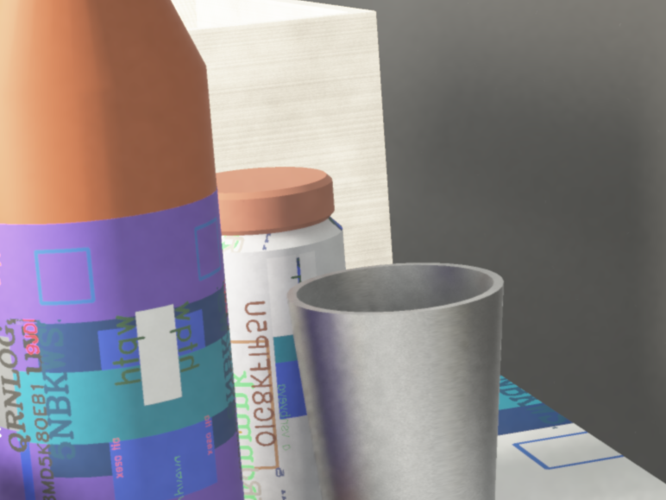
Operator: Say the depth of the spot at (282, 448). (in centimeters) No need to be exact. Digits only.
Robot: 64
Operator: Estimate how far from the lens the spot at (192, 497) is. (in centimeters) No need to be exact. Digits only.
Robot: 53
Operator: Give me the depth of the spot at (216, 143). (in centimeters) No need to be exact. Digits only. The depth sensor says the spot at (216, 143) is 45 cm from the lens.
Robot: 45
